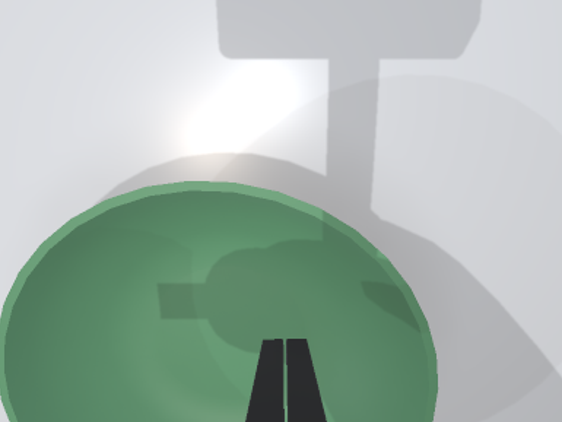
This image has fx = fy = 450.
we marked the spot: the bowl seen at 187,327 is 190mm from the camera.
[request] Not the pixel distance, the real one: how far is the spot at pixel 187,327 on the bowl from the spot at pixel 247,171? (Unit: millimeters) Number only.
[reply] 71
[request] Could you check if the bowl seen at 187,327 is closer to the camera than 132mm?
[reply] No
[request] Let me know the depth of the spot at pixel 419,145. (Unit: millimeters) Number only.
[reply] 168
